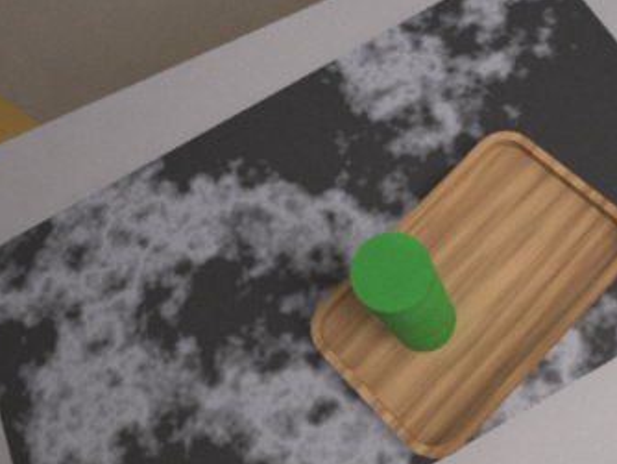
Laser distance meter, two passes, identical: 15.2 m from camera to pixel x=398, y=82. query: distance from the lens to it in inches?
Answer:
I think there's been a mix-up: it looks like 15.2 in, not 15.2 m.
